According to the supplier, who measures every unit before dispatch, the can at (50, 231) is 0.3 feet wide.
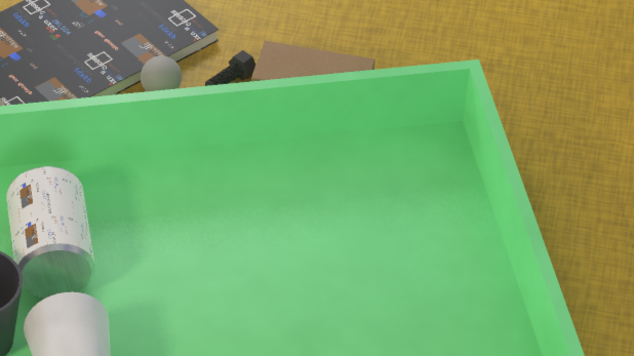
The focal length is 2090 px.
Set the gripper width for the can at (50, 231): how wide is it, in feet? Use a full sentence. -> For the can at (50, 231), the width is 0.3 feet.
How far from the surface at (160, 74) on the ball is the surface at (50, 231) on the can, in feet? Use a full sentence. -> The distance from the surface at (50, 231) on the can to the surface at (160, 74) on the ball is 1.2 feet.
